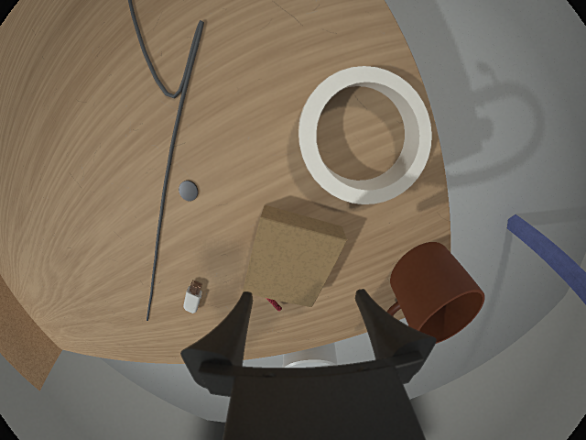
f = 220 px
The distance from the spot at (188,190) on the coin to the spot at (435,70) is 40.7 inches.
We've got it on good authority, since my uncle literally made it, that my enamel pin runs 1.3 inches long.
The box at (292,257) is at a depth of 6.9 inches.
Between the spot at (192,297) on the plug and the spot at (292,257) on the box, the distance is 5.3 inches.
